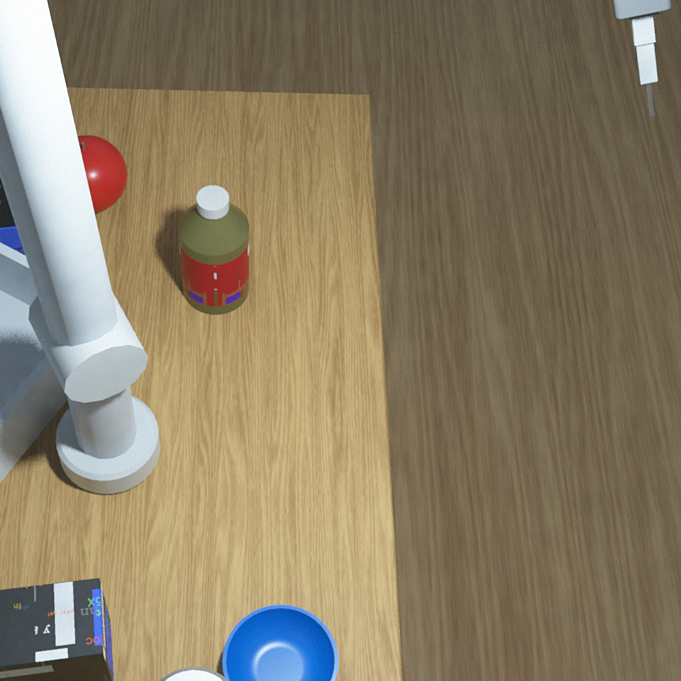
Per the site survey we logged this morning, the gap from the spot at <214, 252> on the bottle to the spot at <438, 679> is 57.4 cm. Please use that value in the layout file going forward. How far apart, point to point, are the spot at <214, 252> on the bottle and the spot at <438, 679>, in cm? 57.4
